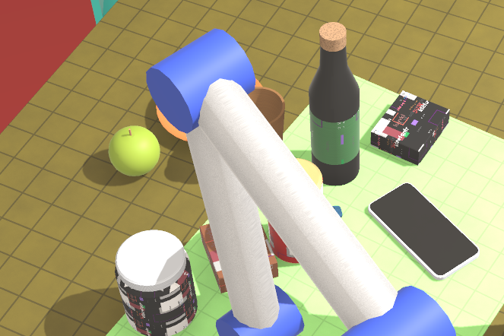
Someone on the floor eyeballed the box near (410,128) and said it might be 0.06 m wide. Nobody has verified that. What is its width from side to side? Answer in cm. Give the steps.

Depth ≈ 152.6 cm
Edge pixels: (383, 116), (437, 139)
Size in the image = √((437 - 383)² + (139 - 116)²) = 59 px
Focal length ≈ 1200 px
Physical size = depth · size in the image / focal length = 152.6 · 59 / 1200 = 7.5 cm
